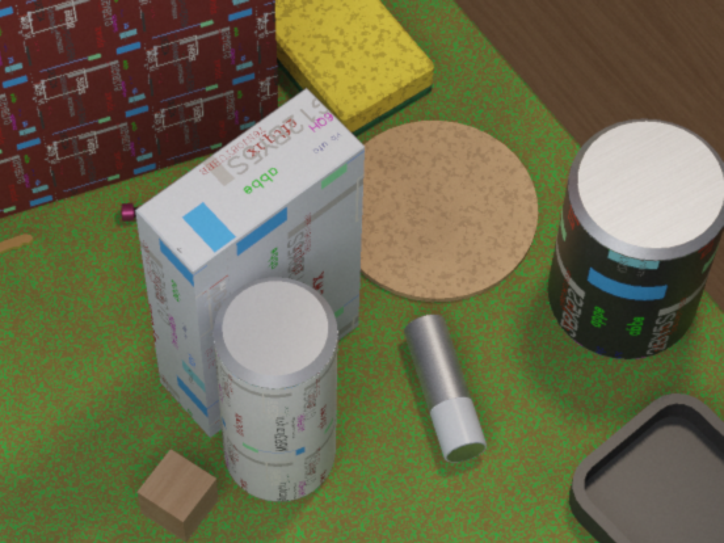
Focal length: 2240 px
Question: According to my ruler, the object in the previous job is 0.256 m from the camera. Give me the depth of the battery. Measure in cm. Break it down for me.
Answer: Physical size: about 2.1 cm
Endpoints: (423, 395), (464, 381)
Apparent size = sqrt((464 - 423)^2 + (395 - 381)^2) = 43 px
Distance from the camera = focal length * physical size / apparent size = 2240 * 2.1 / 43 = 109.4 cm
